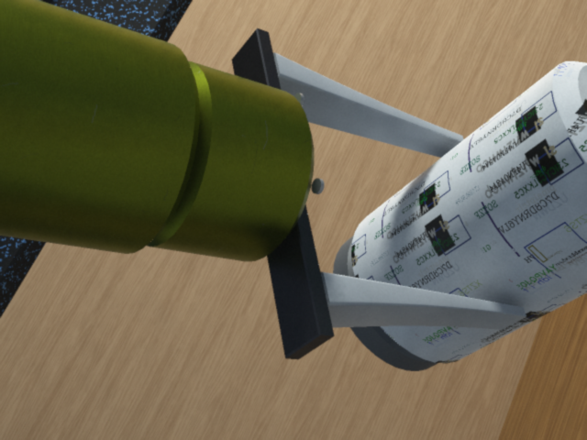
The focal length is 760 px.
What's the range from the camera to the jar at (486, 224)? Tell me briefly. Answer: Somewhere near 11.2 in.
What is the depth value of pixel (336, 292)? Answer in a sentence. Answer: Pixel (336, 292) sits about 9.2 in away.
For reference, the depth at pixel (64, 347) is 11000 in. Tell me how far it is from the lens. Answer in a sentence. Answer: About 54.6 in, going by the photo. Is 11000 in a typo?
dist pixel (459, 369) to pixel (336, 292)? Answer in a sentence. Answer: I get 44.7 in.
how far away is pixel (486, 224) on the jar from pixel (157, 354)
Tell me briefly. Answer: Looks like 45.4 in.
